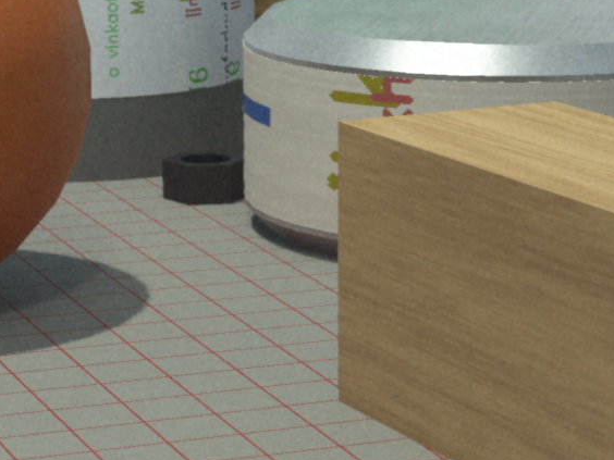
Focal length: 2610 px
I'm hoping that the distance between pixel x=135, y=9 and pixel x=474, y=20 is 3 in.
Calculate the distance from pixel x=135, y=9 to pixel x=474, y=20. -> 2.9 in.
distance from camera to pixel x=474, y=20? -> 16.3 in.
